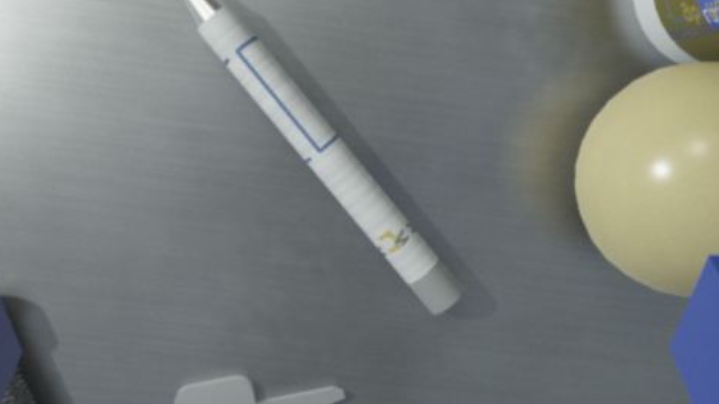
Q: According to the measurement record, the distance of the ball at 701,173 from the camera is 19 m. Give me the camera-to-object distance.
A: I think there's been a mix-up: it looks like 19 cm, not 19 m.
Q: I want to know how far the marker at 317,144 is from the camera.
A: 23.7 cm
